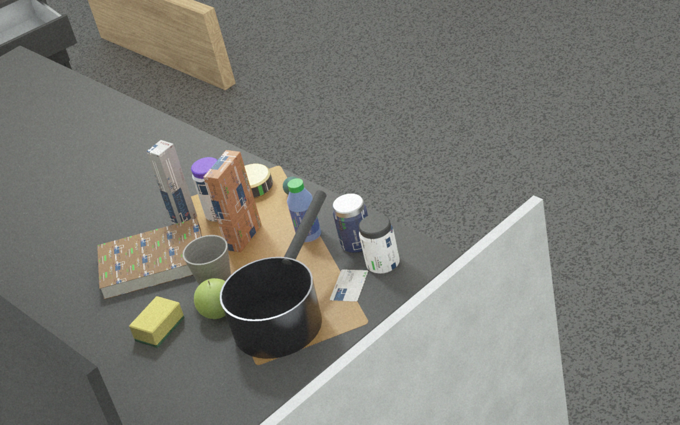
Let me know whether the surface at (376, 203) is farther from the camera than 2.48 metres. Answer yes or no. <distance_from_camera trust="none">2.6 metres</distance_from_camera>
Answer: yes
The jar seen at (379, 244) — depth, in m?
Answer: I'd estimate 2.26 metres.
